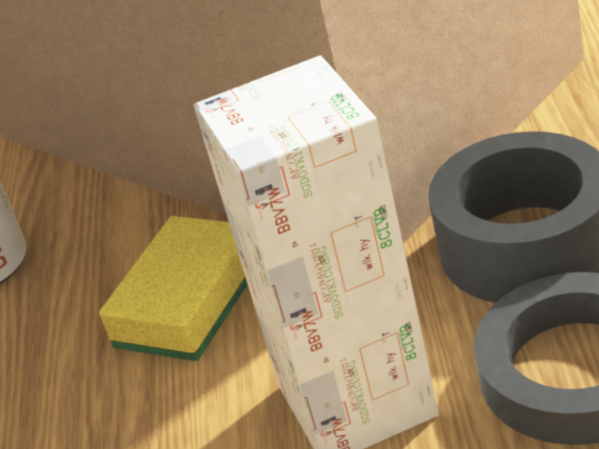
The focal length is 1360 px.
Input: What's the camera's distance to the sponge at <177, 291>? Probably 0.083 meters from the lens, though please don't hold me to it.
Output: 0.836 meters
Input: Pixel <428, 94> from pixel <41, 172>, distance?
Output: 0.334 meters
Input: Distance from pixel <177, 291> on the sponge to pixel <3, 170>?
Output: 0.275 meters
